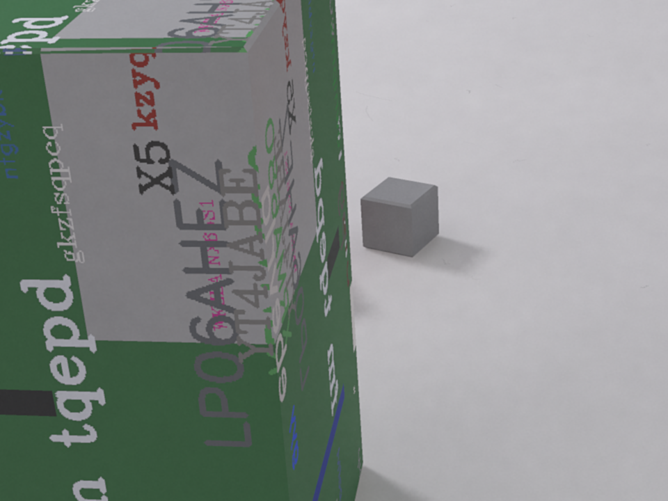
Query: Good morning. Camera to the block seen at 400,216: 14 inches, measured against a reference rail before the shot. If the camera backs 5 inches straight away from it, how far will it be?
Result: Going by the figure you gave, it's 19 inches.
